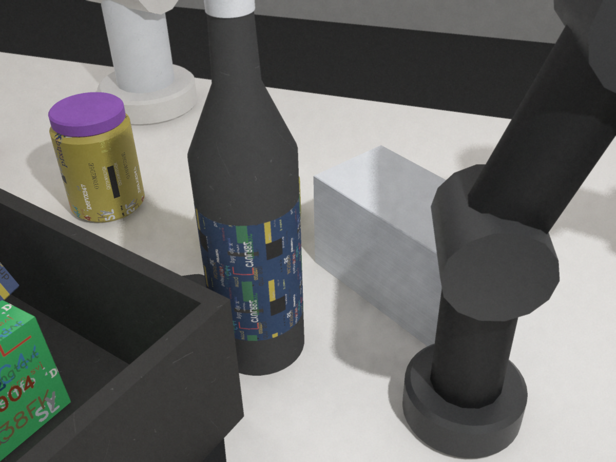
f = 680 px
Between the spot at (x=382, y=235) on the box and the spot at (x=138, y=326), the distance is 205 mm.
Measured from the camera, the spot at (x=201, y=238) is 491 mm away.
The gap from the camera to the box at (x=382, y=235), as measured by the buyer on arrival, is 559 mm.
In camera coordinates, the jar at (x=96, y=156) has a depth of 672 mm.
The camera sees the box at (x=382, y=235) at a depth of 559 mm.
